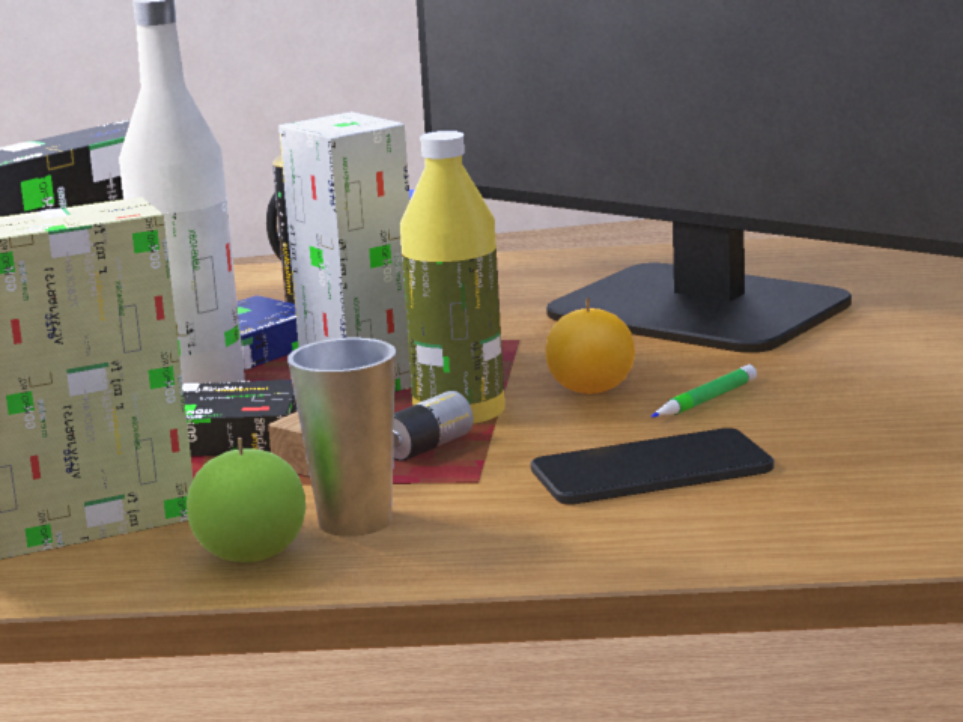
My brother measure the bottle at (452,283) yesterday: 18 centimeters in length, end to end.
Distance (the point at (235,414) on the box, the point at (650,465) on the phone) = 29 centimeters
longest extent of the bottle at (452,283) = 18 centimeters
